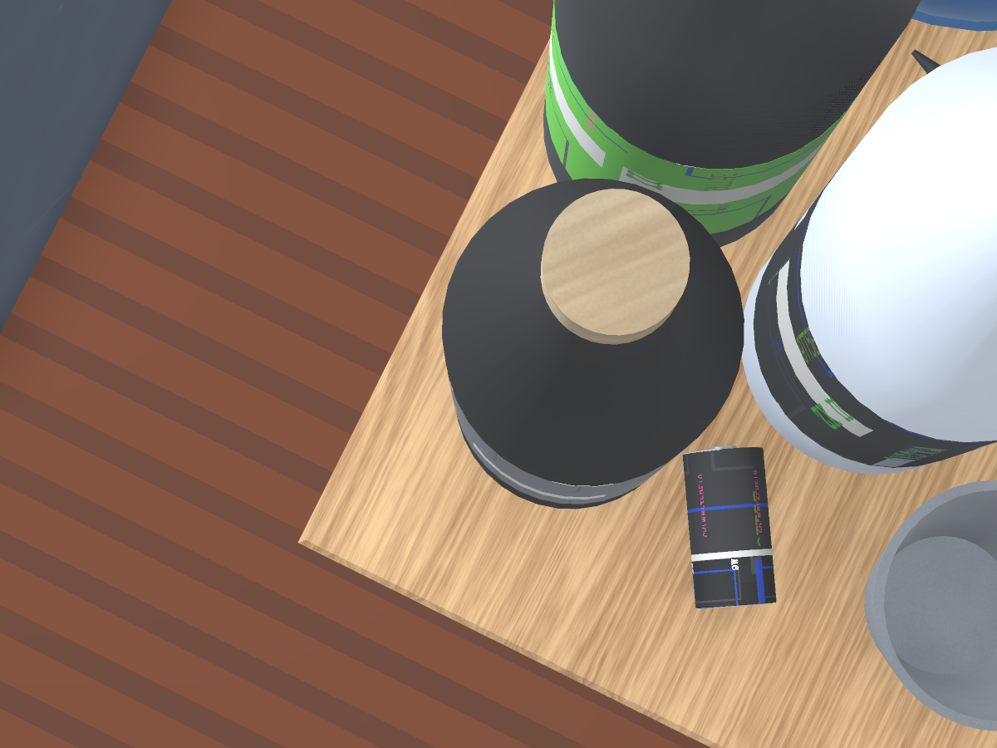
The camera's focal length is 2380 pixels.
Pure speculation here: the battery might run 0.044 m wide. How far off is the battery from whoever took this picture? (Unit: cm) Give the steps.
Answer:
True size ~ 2.6 cm
Endpoints: (688, 529), (769, 522)
Size in the image = sqrt((769 - 688)**2 + (529 - 522)**2) = 81 px
Distance = focal length * true size / size in the image = 2380 * 2.6 / 81 = 76.4 cm
